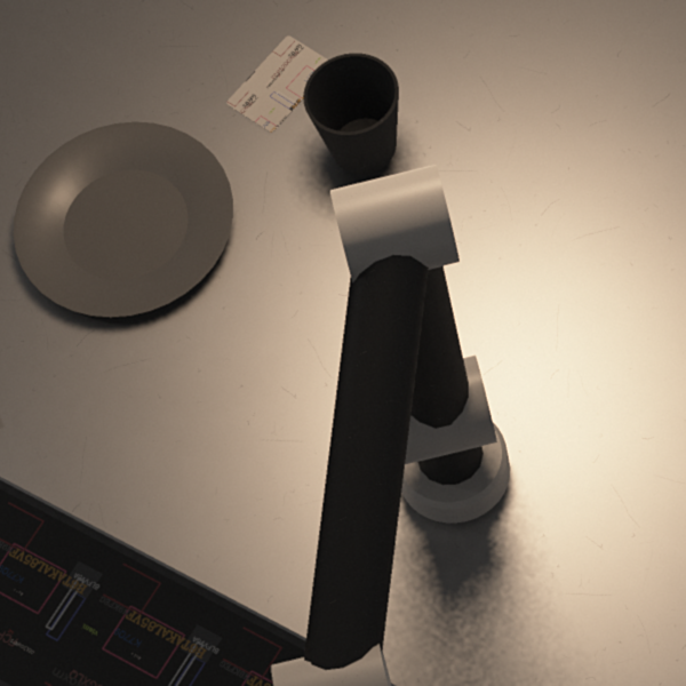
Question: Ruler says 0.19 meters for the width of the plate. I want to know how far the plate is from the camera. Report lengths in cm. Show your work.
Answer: Real size = 19.0 cm (your figure)
Opposite edges: (14, 219), (231, 219)
Size in the image = 231 - 14 = 217 px
Focal length ≈ 2920 px
Depth = focal length × real size / size in the image = 2920 × 19.0 / 217 = 255.7 cm
